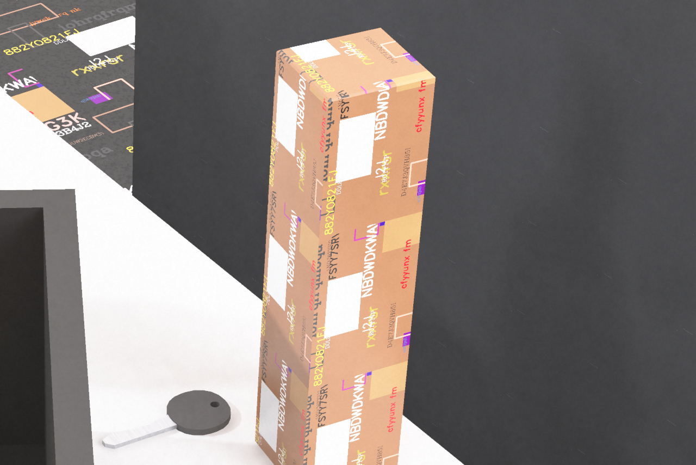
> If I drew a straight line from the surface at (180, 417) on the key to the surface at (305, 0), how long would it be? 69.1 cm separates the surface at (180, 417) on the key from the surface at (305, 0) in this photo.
69.1 cm
